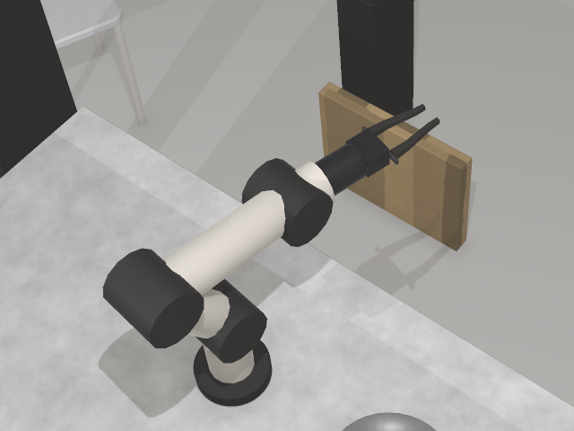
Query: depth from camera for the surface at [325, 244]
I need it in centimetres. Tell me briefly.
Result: The depth of the surface at [325, 244] is 333 centimeters.
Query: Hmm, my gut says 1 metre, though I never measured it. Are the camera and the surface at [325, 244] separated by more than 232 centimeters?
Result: yes
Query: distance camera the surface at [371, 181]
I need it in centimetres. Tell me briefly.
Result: The surface at [371, 181] has a depth from the camera of 332 centimeters.
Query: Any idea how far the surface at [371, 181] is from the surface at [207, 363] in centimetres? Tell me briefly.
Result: Taking depth into account, the surface at [371, 181] and the surface at [207, 363] are 134 centimeters apart.
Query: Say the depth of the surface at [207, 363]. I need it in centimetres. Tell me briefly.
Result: The camera is separated from the surface at [207, 363] by 208 centimeters.
